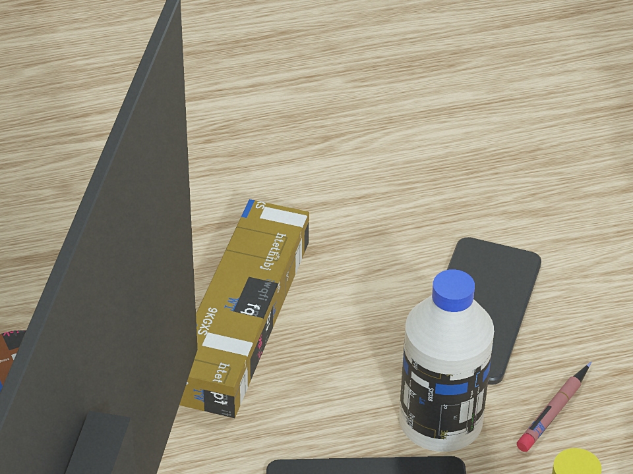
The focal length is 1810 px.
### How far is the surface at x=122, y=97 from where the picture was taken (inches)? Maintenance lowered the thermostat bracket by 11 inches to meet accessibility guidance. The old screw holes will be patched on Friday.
Roughly 65.7 inches from the viewpoint.

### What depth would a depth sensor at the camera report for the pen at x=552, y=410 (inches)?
It's about 54.9 inches away.

